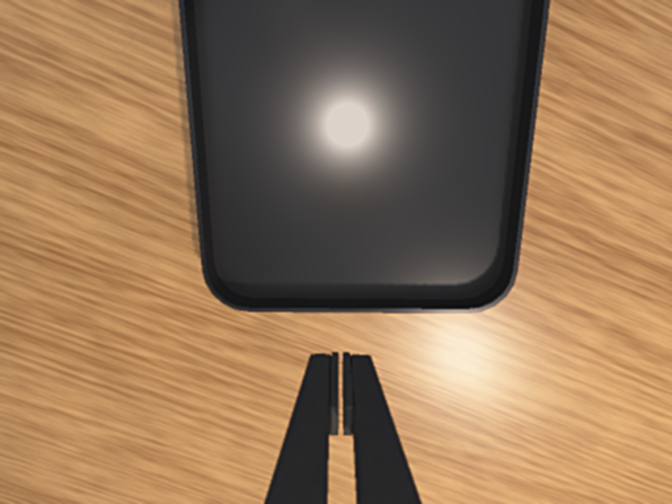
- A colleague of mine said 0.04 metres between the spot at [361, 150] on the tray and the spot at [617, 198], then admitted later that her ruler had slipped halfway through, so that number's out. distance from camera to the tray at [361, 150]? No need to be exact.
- 0.27 metres
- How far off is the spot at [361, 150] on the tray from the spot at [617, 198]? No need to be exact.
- 0.16 metres
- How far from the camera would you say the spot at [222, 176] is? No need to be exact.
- 0.27 metres
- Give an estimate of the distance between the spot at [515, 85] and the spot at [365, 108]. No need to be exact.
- 0.09 metres
